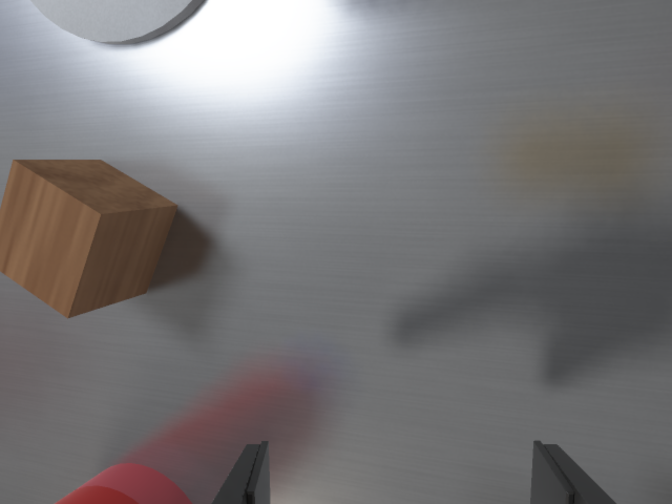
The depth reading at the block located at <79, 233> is 15 cm.
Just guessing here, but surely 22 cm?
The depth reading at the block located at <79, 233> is 15 cm.
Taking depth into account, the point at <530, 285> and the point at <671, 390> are 4 cm apart.
